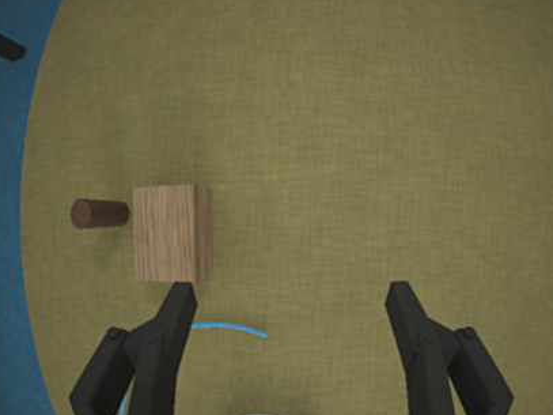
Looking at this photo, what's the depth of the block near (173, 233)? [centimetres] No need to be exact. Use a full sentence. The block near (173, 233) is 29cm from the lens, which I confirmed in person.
The depth of the block near (173, 233) is 29cm.
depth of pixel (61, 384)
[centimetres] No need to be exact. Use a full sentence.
The range from the camera to pixel (61, 384) is 37cm.
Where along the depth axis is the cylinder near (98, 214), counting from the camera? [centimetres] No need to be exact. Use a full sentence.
The z-distance from the camera to the cylinder near (98, 214) is 29cm.
